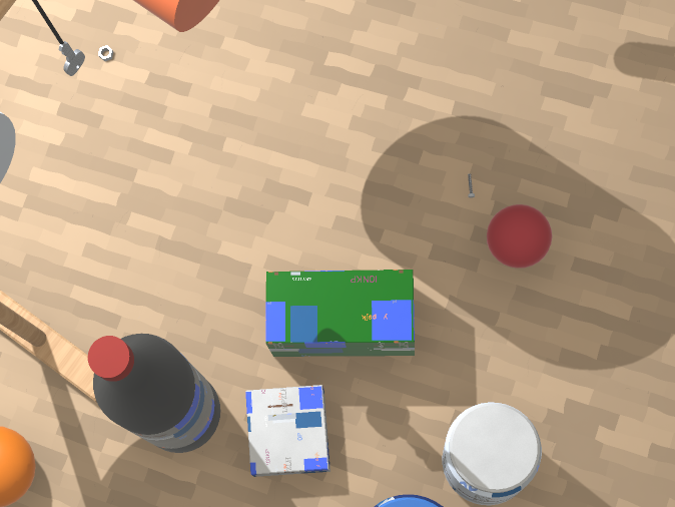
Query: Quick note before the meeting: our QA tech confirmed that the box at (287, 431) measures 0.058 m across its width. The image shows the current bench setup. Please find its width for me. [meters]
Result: Using the given value, 0.058 m.
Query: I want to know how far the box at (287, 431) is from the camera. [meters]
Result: The camera is 0.997 m from the box at (287, 431).
